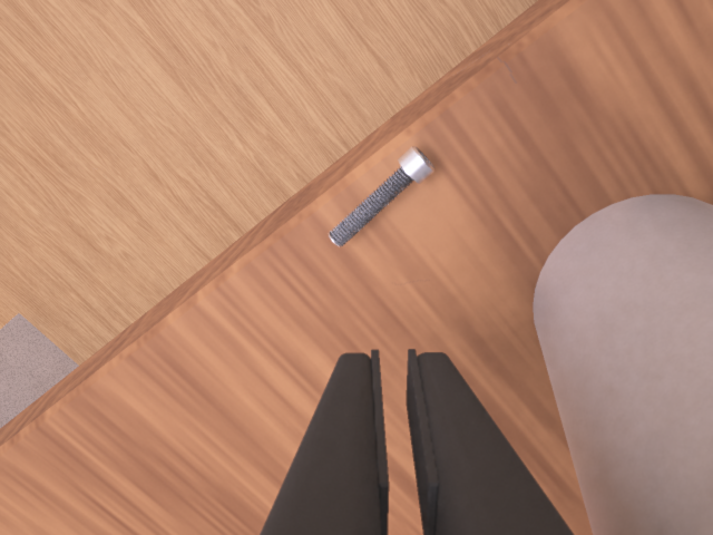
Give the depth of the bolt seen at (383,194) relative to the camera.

14.4 centimeters

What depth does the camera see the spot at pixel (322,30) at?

100 centimeters

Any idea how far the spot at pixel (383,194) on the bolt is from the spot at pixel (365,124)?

94.4 centimeters

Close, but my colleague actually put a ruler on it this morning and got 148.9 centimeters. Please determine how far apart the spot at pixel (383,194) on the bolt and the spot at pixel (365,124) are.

148.9 centimeters

